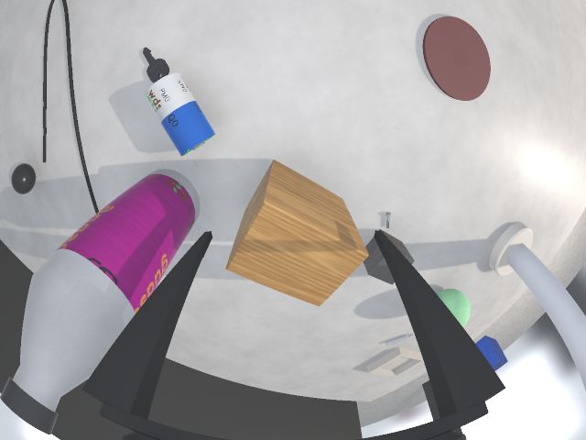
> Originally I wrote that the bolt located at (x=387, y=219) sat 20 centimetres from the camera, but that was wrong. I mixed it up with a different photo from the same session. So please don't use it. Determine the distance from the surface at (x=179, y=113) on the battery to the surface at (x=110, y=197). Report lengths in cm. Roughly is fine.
15 centimetres
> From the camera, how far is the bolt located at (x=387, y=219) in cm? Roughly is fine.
22 centimetres
